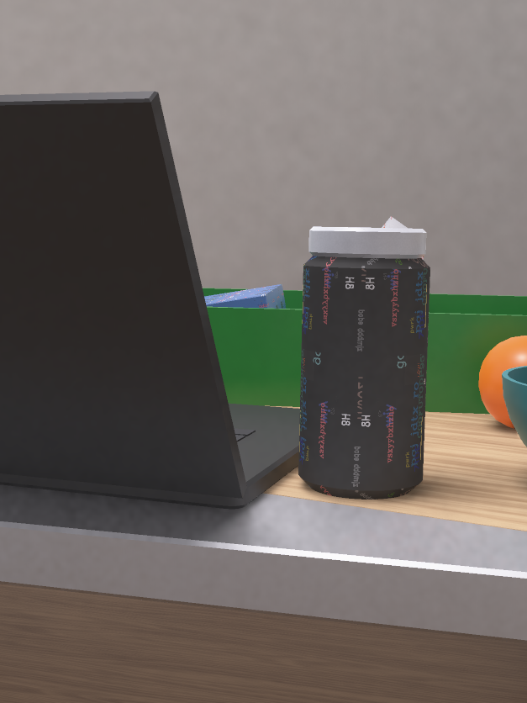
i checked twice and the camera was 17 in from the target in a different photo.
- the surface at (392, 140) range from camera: 157.4 in.
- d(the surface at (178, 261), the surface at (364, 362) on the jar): 5.4 in.
